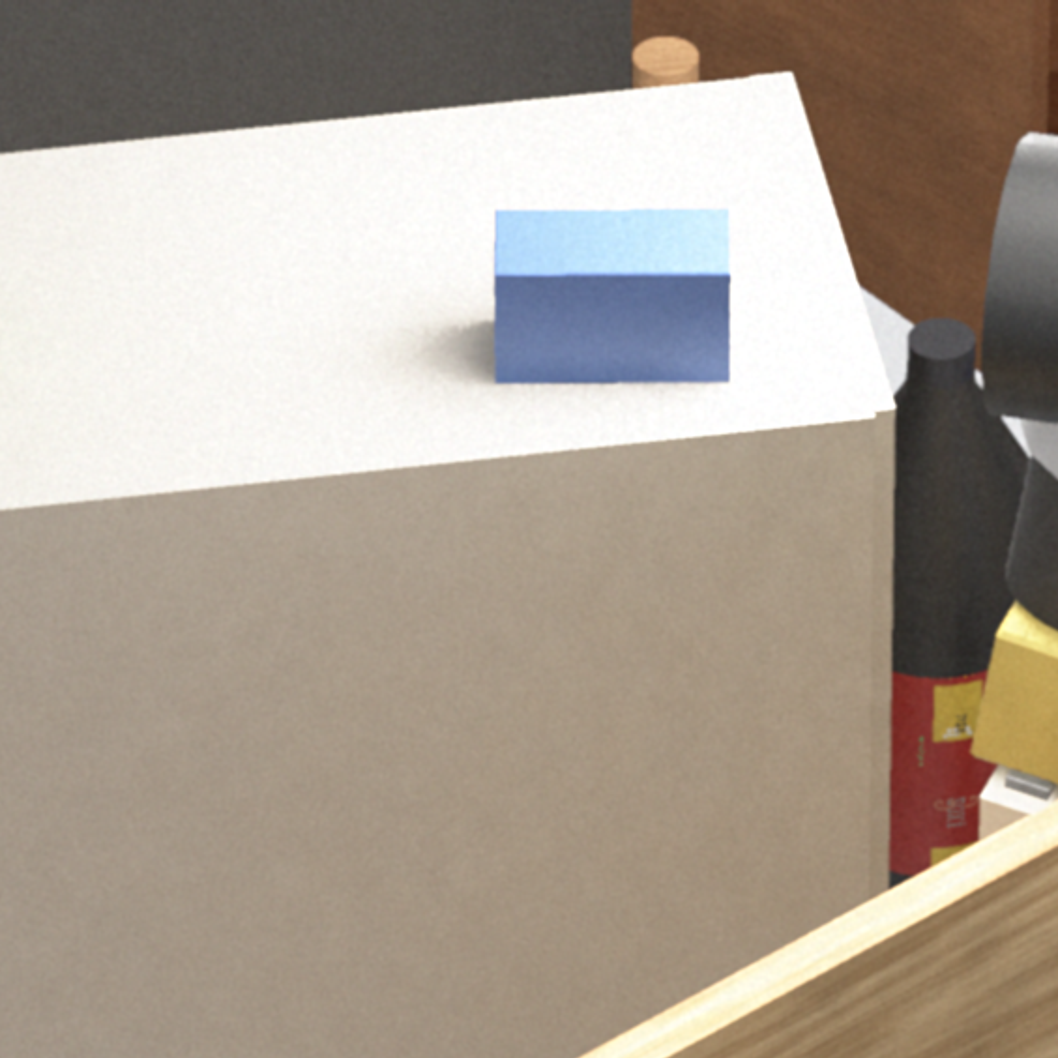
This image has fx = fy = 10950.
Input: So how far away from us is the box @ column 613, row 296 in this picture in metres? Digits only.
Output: 4.38
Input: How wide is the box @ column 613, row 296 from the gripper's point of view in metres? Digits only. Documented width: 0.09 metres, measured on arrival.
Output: 0.09
